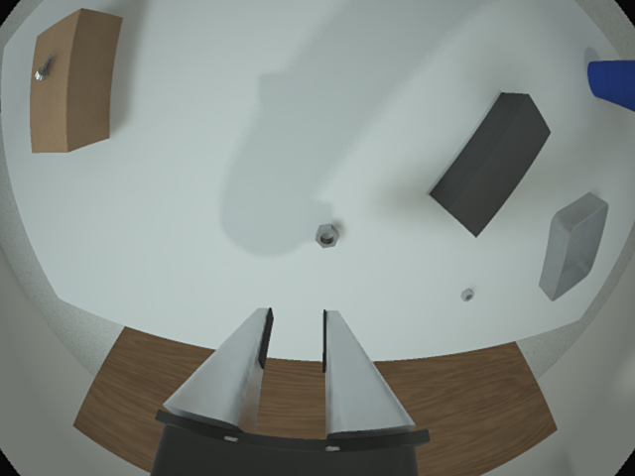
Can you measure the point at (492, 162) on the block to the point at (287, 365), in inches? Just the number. 25.9
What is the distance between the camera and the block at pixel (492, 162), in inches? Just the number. 5.7
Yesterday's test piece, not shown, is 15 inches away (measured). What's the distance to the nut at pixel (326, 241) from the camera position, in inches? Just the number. 8.8
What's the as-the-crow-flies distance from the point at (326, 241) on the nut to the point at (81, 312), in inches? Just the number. 110.2
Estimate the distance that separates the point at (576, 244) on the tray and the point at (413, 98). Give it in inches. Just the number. 15.1
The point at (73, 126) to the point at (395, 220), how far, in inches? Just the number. 12.5
